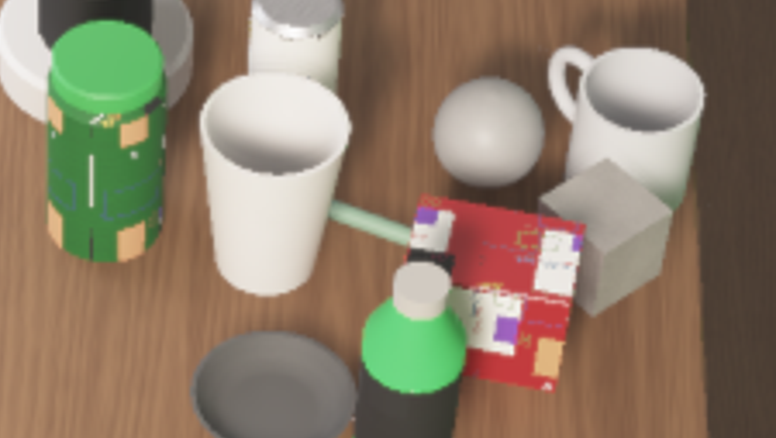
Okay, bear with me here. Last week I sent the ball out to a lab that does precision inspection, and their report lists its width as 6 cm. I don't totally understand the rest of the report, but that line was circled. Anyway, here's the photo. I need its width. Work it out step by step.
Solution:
True size ~ 6.0 cm (as stated)
So the width is 6.0 cm.
